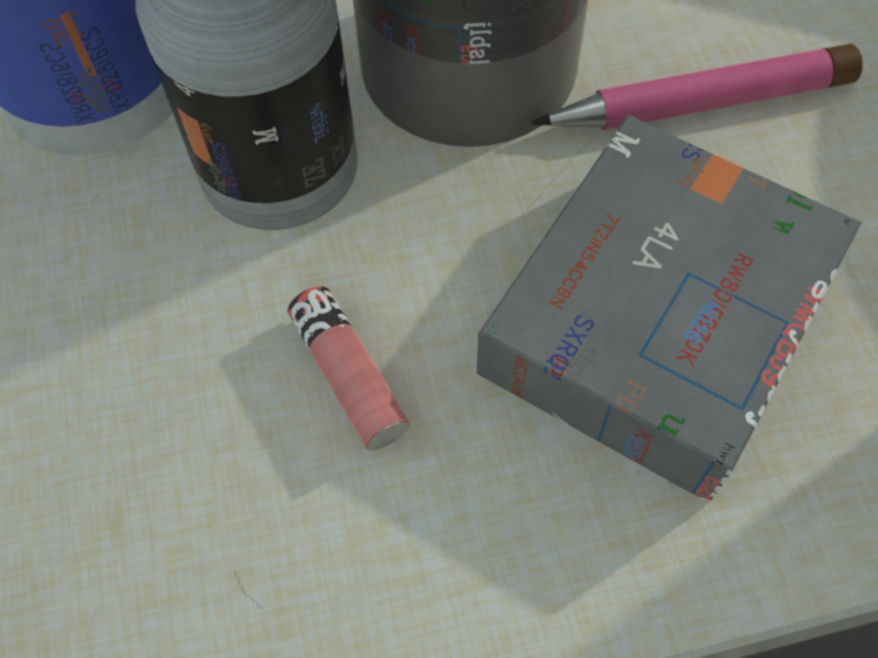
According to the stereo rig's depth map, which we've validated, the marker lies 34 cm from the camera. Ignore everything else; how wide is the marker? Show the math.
Distance = 34.0 cm (from the question)
Edge pixels: (693, 72), (700, 111)
Apparent size = sqrt((700 - 693)^2 + (111 - 72)^2) = 40 px
Focal length ≈ 1020 px
Physical size = distance * apparent size / focal length = 34.0 * 40 / 1020 = 1.3 cm
